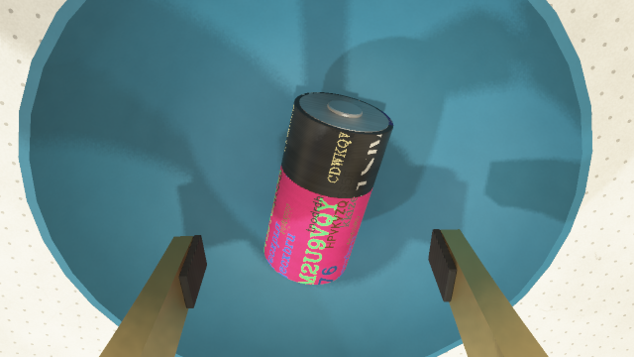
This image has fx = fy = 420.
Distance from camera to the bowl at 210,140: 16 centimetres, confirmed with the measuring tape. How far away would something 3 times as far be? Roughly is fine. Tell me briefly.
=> It works out to 48 centimetres.
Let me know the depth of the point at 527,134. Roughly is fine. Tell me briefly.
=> Depth: 14 centimetres.
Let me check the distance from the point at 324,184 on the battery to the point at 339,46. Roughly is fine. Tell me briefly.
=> Straight line: 5 centimetres.
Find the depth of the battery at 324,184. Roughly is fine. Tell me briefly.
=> It's 13 centimetres away.
